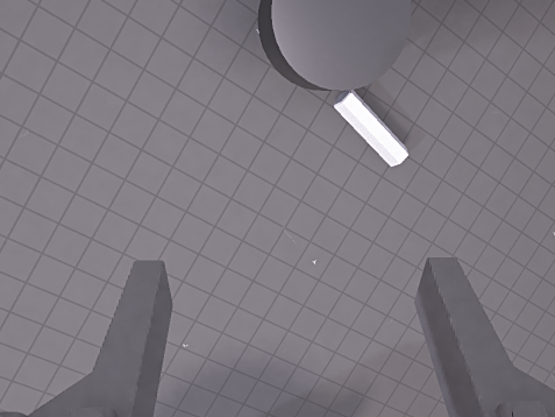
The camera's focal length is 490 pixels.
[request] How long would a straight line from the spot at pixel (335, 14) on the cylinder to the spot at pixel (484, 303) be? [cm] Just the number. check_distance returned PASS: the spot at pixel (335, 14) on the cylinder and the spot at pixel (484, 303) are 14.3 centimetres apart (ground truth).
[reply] 14.3
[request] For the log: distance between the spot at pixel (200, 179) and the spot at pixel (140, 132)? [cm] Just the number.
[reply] 2.7
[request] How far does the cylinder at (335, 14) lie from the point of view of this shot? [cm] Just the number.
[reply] 15.2
